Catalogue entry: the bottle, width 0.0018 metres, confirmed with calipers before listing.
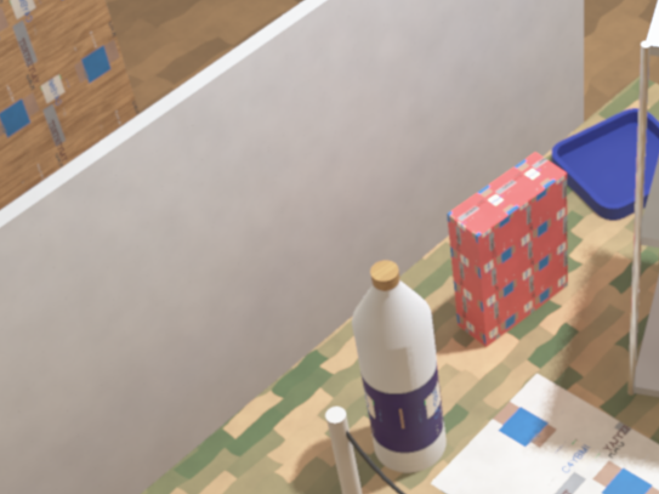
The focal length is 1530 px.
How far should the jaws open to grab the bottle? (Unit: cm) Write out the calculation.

0.0018 metres can't be right, so I'll go by the picture.
Distance from the camera: about 171.1 cm
Edges: (360, 371), (436, 361)
Size in pixels = sqrt((436 - 360)^2 + (371 - 361)^2) = 77 px
True size = distance from the camera * size in pixels / focal length = 171.1 * 77 / 1530 = 8.6 cm
